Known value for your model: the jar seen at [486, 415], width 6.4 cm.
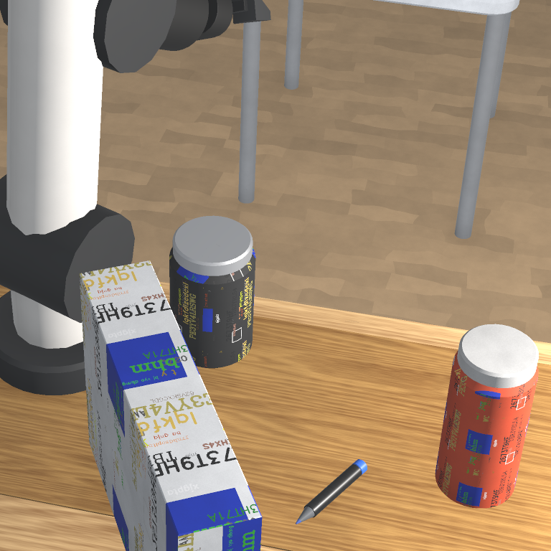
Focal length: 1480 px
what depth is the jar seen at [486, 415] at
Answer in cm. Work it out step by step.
True span: about 6.4 cm (as stated)
Edge pixels: (445, 408), (527, 424)
Span in pixels = sqrt((527 - 445)^2 + (424 - 408)^2) = 84 px
Distance from the camera = focal length * true span / span in pixels = 1480 * 6.4 / 84 = 112.8 cm
